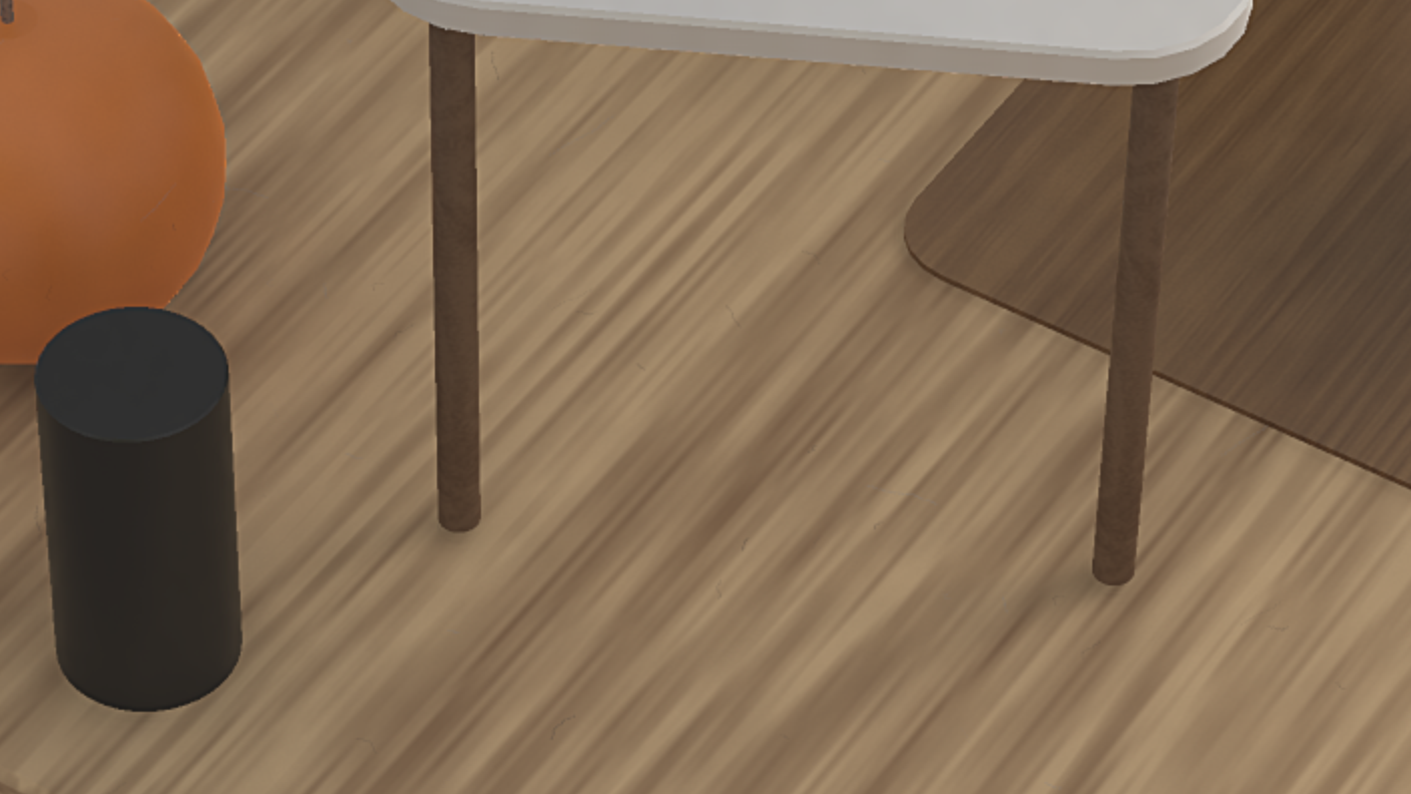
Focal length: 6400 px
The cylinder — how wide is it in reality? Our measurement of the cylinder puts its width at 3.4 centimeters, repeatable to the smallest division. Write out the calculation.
Real size = 3.4 cm (as stated)
There's nothing to calculate: the width is 3.4 cm.
